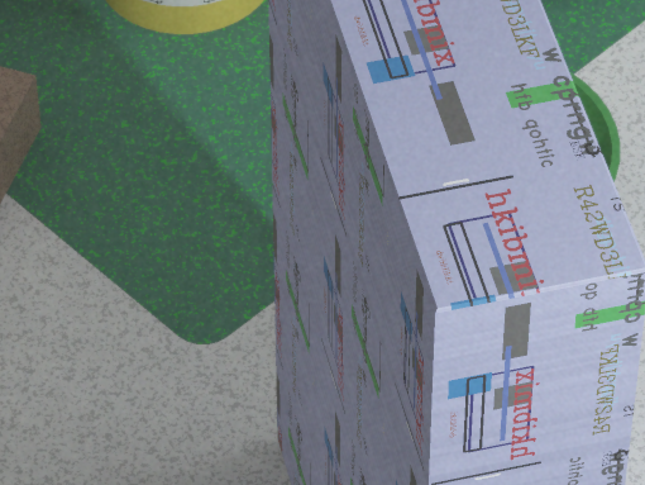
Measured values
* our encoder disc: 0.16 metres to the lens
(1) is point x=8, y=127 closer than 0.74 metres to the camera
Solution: No
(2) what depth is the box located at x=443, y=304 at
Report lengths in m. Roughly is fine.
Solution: Approximately 0.8 metres
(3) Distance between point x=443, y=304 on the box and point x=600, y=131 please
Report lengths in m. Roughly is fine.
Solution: Approximately 0.39 metres
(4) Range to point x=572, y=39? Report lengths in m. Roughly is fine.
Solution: Approximately 1.25 metres
